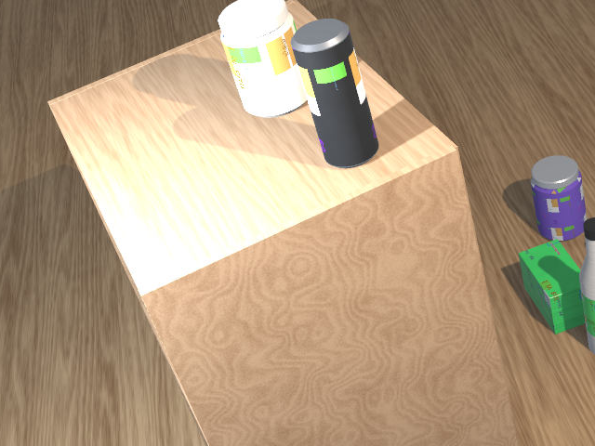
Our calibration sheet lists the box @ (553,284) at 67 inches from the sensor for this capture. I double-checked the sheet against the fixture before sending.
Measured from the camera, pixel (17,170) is 100 inches away.
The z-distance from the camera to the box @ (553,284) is 67 inches.
